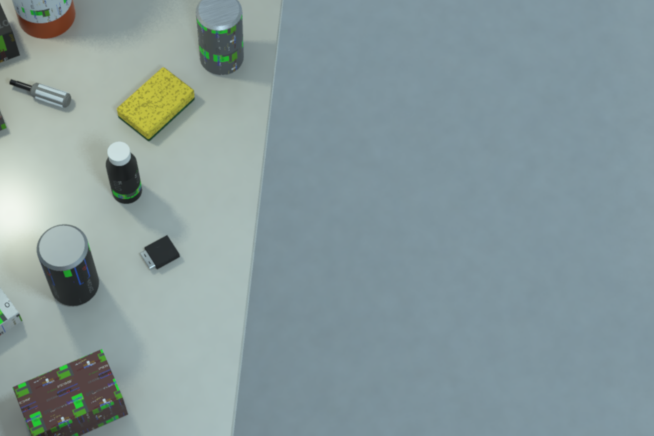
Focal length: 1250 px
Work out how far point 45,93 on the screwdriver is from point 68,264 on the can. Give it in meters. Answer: Around 0.35 m.
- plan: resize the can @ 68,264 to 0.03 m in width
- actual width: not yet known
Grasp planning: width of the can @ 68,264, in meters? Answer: Something like 0.06 m.
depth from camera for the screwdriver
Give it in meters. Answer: Looks like 1.82 m.
